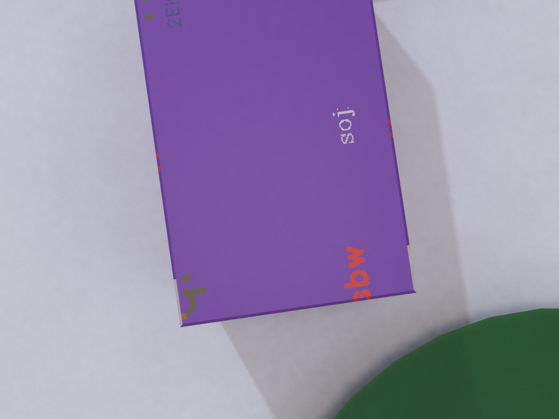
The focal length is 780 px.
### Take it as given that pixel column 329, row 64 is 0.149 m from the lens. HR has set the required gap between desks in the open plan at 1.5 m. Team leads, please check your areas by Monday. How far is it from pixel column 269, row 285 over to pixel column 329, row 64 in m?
about 0.044 m

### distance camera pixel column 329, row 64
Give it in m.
0.149 m

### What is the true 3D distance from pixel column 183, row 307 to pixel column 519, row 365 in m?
about 0.094 m

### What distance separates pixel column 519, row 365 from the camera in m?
about 0.195 m

